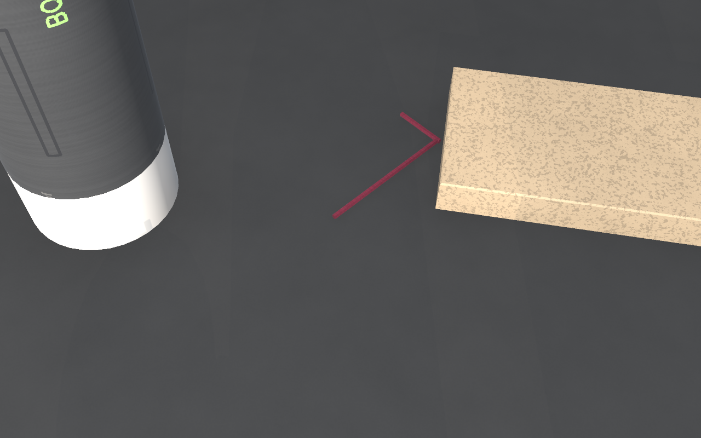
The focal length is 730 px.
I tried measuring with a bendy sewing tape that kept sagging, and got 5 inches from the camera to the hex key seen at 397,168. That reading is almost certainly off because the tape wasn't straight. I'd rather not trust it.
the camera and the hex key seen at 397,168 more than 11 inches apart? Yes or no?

yes

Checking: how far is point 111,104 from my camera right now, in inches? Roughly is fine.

12

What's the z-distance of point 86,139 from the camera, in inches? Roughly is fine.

12

